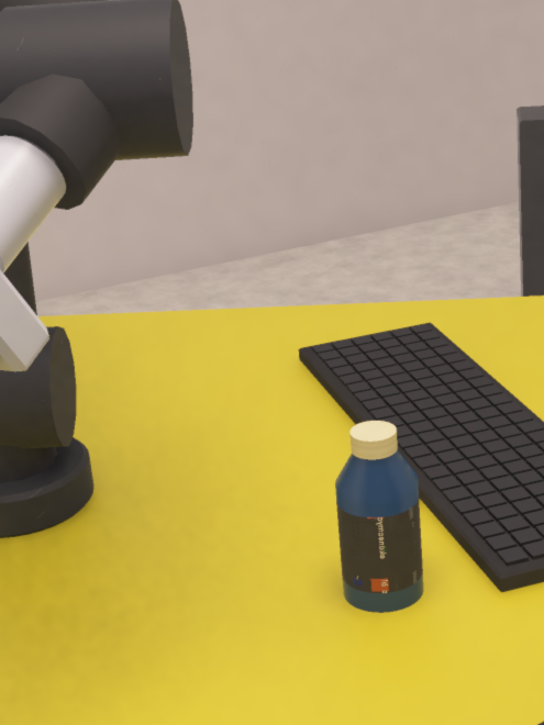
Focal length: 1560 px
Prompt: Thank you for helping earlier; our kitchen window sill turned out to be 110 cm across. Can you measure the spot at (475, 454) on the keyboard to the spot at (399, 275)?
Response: 277.9 cm

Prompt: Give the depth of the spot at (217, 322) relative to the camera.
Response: 152.6 cm

